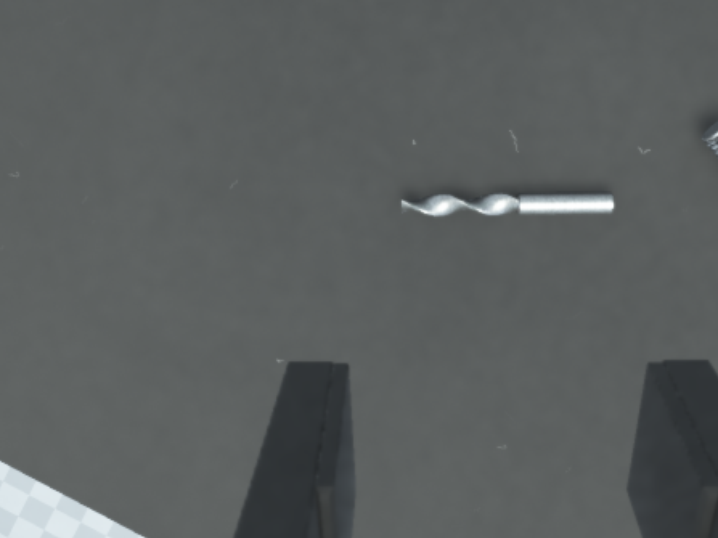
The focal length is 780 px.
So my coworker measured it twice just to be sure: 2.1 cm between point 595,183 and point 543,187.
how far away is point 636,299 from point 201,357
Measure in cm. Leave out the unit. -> 19.5
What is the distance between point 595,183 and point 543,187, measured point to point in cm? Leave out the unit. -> 2.1
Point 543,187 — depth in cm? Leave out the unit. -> 32.1
